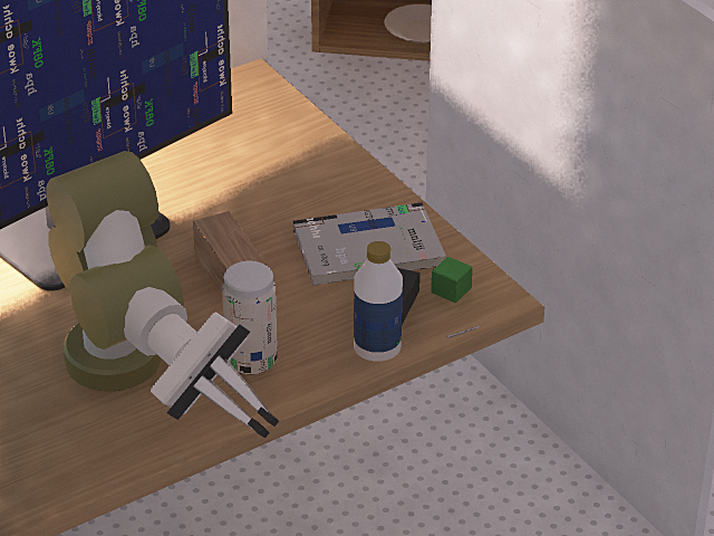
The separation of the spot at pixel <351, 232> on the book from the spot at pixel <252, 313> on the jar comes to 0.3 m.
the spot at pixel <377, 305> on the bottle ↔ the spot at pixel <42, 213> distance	0.5 m
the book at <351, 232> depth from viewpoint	2.6 m
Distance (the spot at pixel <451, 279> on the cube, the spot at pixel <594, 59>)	0.5 m
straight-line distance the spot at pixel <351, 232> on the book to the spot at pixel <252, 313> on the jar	0.3 m
